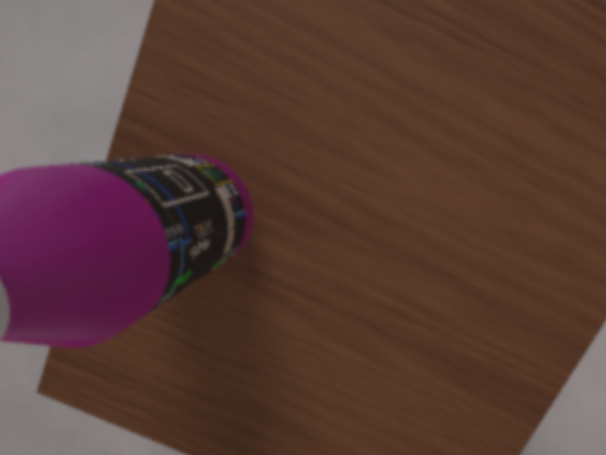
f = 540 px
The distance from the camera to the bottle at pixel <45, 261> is 0.16 metres.
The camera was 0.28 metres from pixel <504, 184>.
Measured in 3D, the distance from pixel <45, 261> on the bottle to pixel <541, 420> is 0.27 metres.
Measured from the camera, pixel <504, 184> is 0.28 metres away.
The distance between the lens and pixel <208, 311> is 0.32 metres.
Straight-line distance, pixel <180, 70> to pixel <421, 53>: 0.12 metres.
